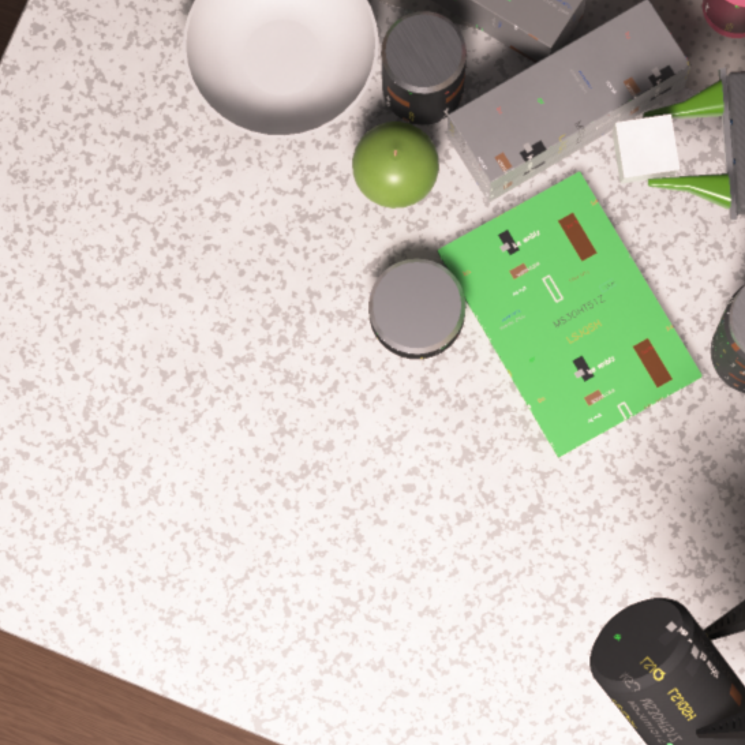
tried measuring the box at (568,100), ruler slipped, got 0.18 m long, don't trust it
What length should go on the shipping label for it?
0.21 m
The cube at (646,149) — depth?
2.68 m
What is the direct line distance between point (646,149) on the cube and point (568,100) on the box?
0.11 m
